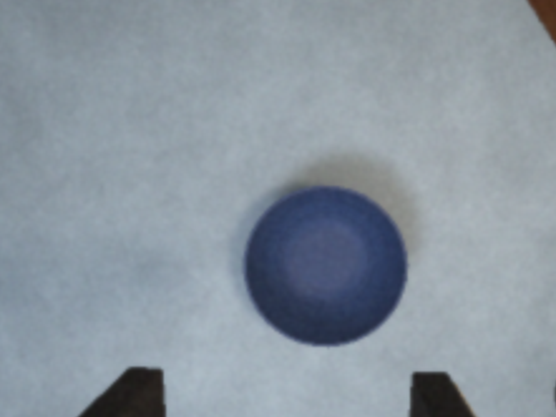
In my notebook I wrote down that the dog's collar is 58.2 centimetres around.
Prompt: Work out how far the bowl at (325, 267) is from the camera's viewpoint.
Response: 47.7 centimetres

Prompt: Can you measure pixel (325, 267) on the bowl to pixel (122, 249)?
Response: 21 centimetres

